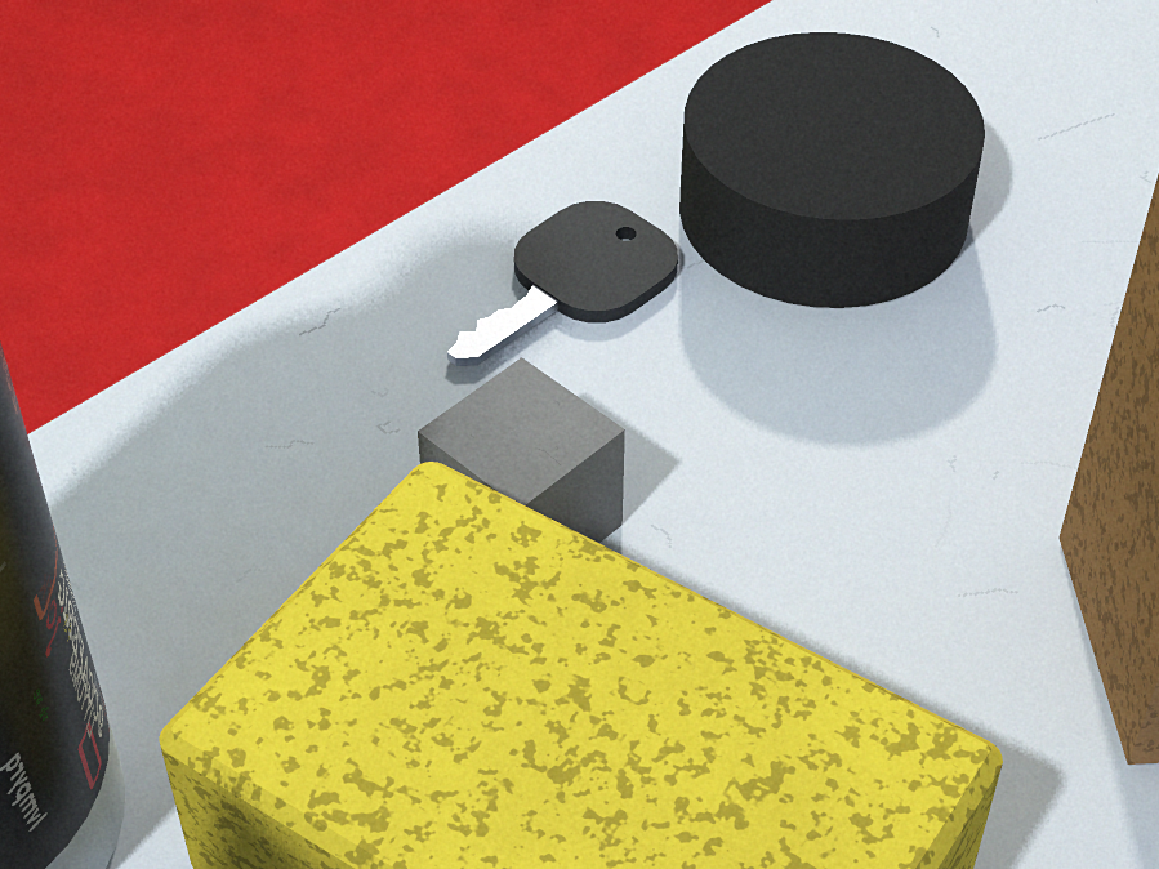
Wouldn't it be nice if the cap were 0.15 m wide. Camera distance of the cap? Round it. About 0.38 m.
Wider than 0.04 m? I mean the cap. Yes
